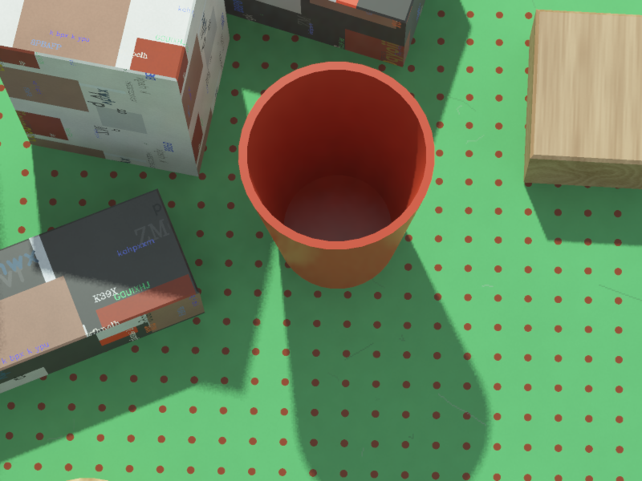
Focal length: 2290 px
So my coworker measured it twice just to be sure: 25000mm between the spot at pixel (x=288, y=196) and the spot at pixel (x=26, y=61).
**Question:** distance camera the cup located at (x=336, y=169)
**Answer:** approximately 904mm

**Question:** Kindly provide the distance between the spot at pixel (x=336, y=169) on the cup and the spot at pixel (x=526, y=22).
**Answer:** approximately 102mm

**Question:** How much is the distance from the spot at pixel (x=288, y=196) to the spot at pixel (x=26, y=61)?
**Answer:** It looks closer to 136mm, so I'd double-check that 25000mm.

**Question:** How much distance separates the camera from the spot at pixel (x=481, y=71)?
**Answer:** approximately 924mm

